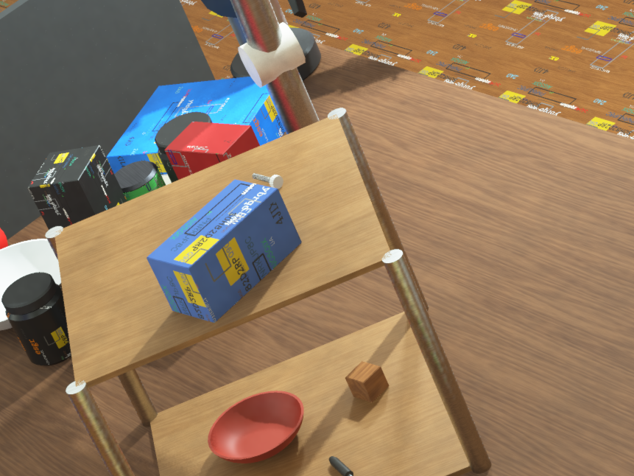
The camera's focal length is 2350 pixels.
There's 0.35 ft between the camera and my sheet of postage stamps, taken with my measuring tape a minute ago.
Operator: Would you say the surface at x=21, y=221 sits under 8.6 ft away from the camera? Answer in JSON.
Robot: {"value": false}
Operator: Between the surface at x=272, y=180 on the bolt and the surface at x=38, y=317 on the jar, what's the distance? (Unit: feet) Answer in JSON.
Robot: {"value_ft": 1.6}
